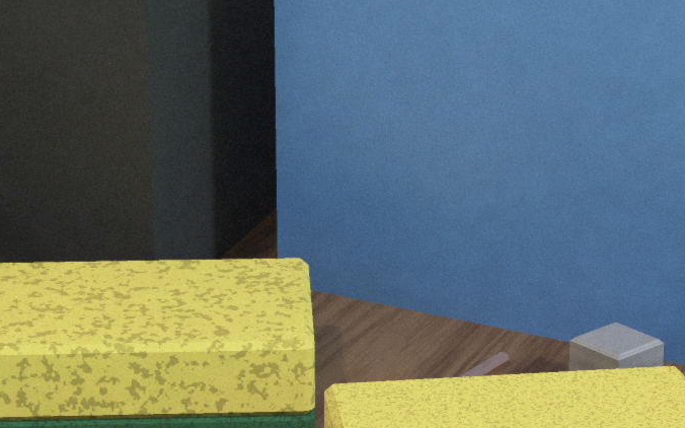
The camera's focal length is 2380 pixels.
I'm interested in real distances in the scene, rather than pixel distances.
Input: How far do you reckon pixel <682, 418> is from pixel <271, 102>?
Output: About 0.275 m.
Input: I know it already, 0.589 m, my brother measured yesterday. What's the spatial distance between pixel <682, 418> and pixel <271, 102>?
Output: 0.589 m.
